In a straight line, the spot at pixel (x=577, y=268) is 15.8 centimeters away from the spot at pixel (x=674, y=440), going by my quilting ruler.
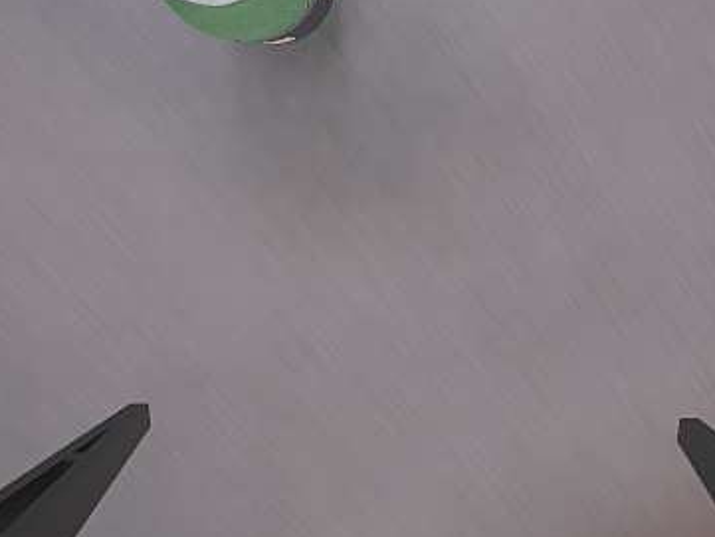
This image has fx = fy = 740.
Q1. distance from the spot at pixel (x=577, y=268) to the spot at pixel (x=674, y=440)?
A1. 15.8 centimeters

